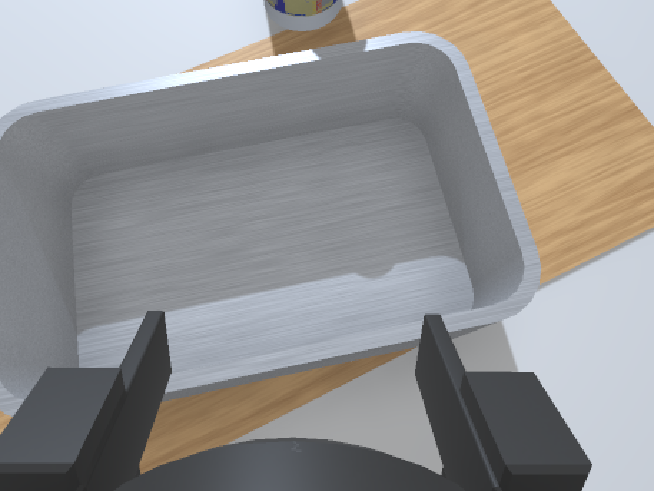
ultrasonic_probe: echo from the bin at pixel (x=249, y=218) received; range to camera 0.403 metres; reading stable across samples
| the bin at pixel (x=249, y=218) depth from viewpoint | 0.403 metres. |
